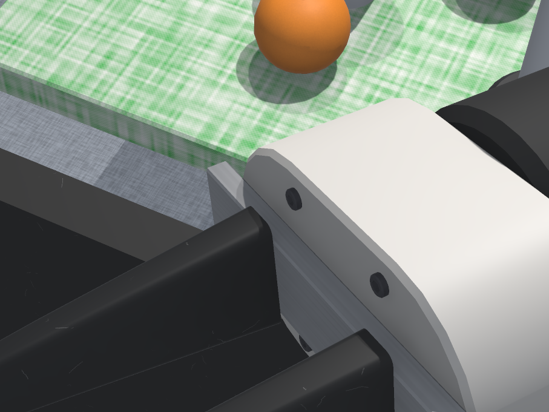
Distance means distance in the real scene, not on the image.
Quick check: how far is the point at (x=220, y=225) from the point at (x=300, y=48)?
47.6 cm

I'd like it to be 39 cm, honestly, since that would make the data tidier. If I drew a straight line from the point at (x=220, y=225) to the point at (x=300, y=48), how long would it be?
47.6 cm

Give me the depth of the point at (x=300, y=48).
71.9 cm

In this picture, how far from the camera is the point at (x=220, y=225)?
25.5 cm

